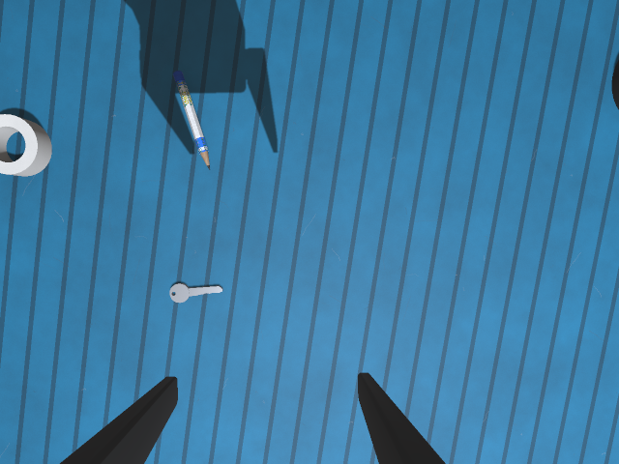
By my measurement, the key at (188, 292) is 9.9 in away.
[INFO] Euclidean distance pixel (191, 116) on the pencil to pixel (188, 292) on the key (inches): 4.9
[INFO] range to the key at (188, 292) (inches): 9.9
